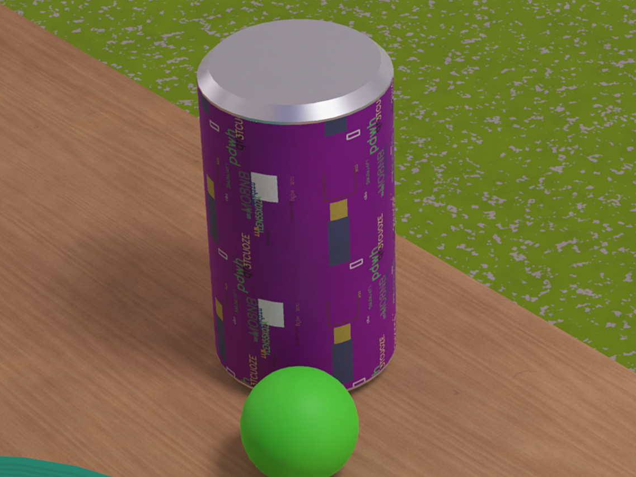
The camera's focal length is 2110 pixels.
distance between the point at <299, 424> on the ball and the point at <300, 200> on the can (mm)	74
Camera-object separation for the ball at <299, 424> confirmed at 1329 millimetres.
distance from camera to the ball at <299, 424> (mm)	1329
